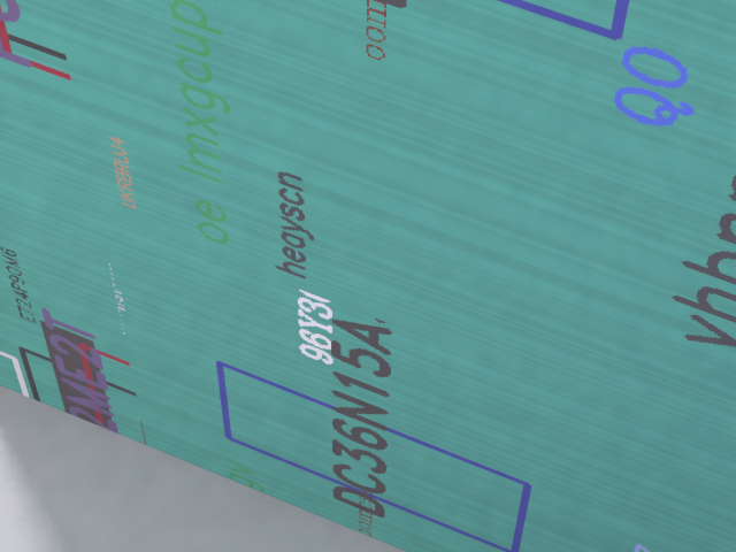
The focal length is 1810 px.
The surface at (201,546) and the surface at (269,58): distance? 183 mm
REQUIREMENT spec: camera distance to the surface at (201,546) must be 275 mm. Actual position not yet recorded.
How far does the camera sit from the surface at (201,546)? 455 mm
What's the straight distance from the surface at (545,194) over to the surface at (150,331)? 136 mm
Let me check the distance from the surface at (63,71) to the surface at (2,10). 16 mm
